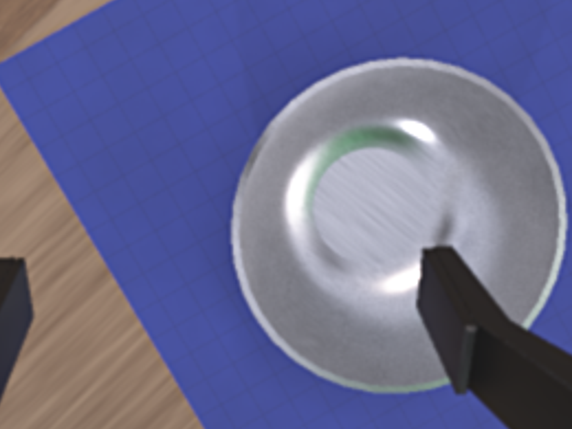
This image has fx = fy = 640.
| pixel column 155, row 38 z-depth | 28.9 cm |
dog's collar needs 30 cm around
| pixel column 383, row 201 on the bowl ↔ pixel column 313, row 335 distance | 7.3 cm |
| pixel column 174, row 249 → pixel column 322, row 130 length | 9.2 cm |
